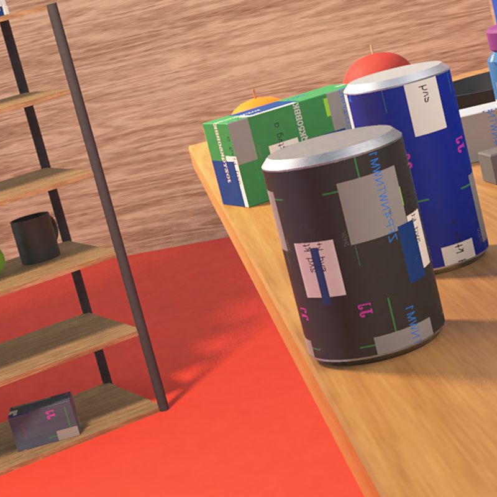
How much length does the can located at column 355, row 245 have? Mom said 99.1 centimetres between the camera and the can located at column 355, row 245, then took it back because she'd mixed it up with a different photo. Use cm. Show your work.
Depth ≈ 72.1 cm
Endpoints: (327, 134), (384, 360)
Apparent size = sqrt((384 - 327)^2 + (360 - 134)^2) = 233 px
Focal length ≈ 1410 px
Real size = depth * apparent size / focal length = 72.1 * 233 / 1410 = 11.9 cm
